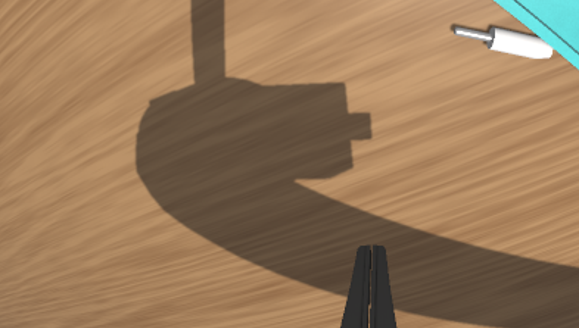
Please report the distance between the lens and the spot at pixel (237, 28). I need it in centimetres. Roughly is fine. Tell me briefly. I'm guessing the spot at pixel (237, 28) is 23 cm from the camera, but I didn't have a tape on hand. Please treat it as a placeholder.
22 cm from the camera.

